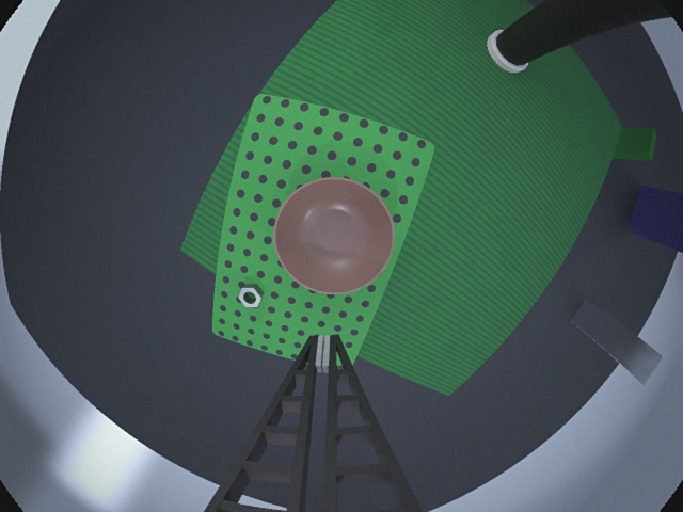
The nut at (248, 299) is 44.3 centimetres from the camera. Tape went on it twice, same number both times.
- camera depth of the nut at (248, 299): 44.3 centimetres.
